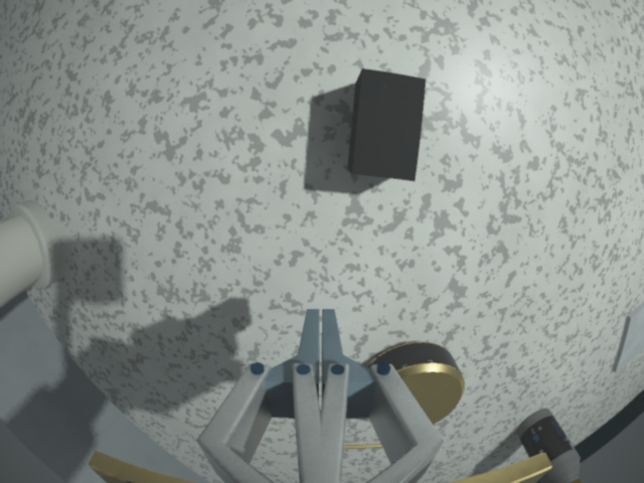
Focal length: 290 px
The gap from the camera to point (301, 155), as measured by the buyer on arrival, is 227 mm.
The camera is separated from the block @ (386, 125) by 175 mm.
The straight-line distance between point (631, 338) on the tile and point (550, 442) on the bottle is 235 mm.
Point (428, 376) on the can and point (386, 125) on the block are 220 mm apart.
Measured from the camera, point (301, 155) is 227 mm away.
